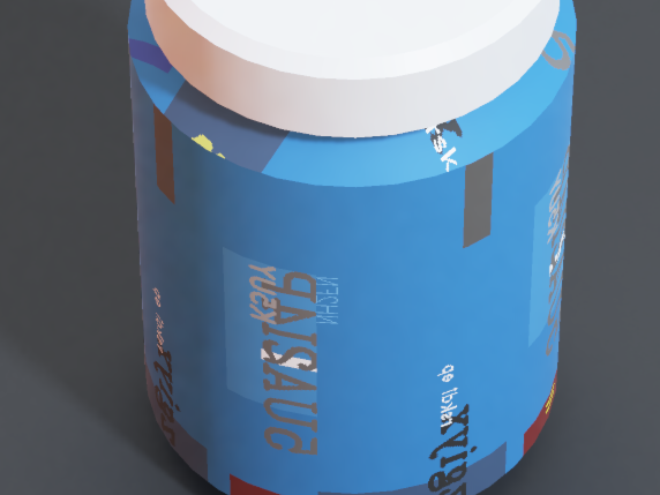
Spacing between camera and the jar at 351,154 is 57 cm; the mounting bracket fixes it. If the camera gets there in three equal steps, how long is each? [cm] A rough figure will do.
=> 19 cm.
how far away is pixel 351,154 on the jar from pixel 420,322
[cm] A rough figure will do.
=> 3 cm.
